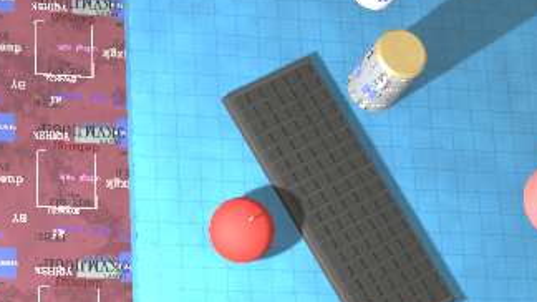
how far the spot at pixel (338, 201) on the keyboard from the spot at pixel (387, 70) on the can About 0.17 m apart.
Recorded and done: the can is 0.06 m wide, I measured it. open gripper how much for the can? You said it's 0.06 m.
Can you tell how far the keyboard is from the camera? It's 2.52 m away.
